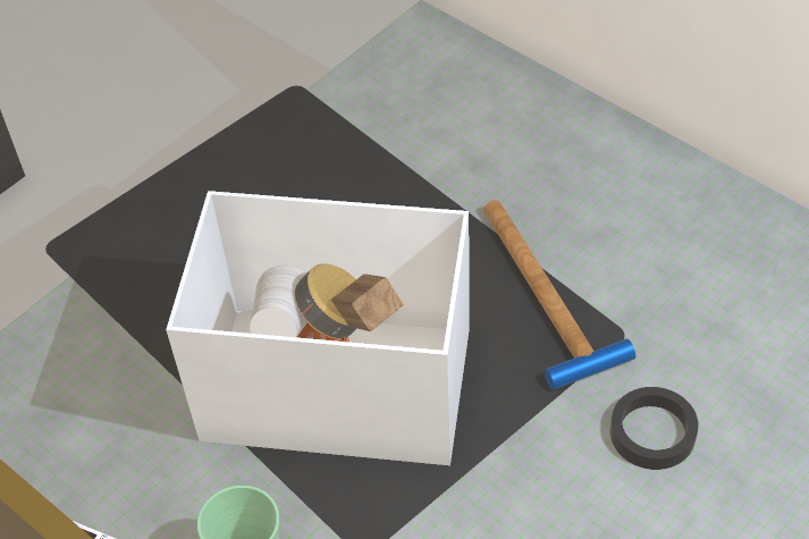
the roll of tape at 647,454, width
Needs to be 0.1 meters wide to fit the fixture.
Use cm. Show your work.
Distance from the camera ≈ 160.5 cm
Endpoints: (611, 428), (697, 428)
Apparent size = 697 − 611 = 86 px
Focal length ≈ 1380 px
True size = distance from the camera × apparent size / focal length = 160.5 × 86 / 1380 = 10.0 cm
